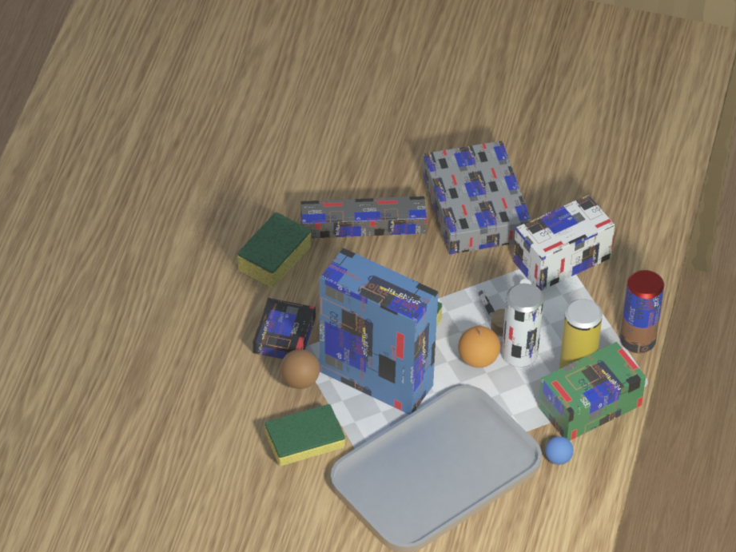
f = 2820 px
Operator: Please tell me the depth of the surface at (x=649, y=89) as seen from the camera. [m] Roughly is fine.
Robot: 4.4
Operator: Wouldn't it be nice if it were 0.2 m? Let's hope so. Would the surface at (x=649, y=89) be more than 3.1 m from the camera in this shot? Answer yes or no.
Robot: yes
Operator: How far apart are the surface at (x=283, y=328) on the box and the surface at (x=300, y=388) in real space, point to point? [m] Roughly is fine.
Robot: 0.1
